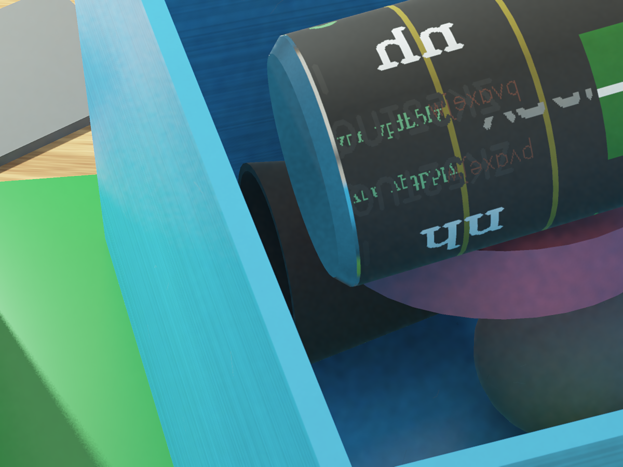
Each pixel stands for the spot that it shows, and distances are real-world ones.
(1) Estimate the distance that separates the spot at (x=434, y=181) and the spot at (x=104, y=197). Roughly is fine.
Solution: 22 centimeters
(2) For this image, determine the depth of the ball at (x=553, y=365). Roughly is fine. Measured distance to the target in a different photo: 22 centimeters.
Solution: 51 centimeters
